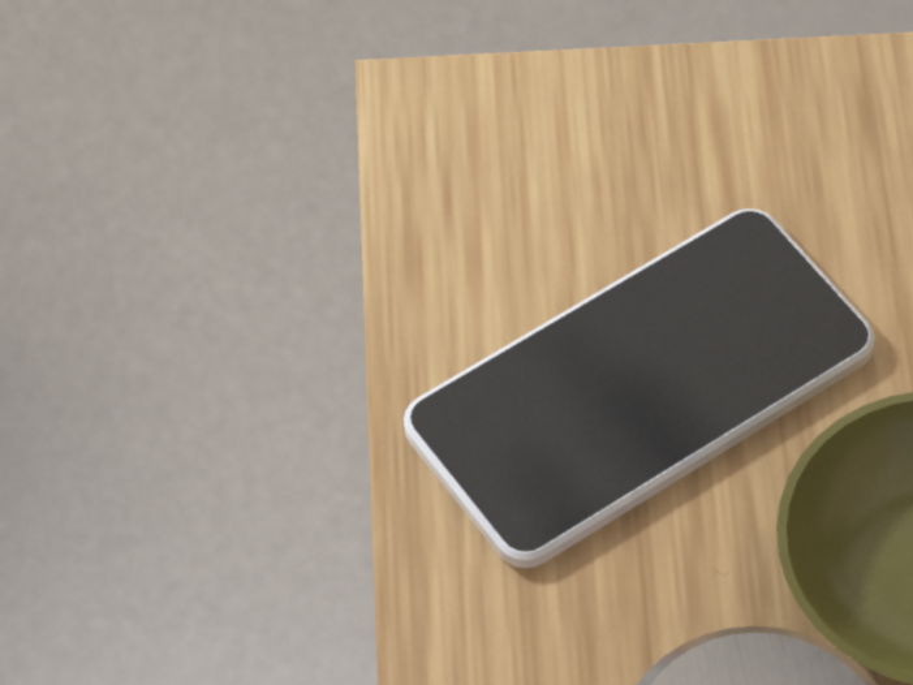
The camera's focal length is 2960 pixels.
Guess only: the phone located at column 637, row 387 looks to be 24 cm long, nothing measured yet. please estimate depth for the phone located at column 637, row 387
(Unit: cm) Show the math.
Actual size: about 14.2 cm
Edges: (454, 497), (819, 271)
Apparent size = sqrt((819 - 454)^2 + (497 - 271)^2) = 429 px
Distance = focal length * actual size / apparent size = 2960 * 14.2 / 429 = 98.0 cm
